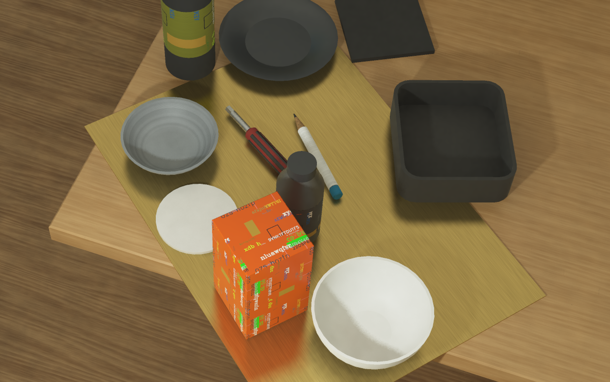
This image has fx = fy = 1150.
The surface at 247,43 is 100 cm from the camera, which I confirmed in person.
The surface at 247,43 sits 100 cm from the camera.
